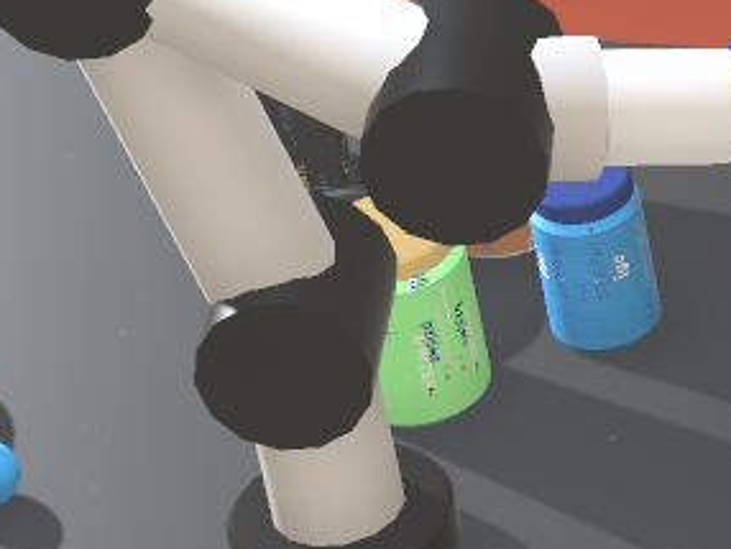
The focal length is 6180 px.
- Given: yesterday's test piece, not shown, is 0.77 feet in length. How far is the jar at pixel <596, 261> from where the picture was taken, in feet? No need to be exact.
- 12 feet
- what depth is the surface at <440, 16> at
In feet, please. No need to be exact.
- 11 feet
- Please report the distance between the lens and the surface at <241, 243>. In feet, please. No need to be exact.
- 11 feet
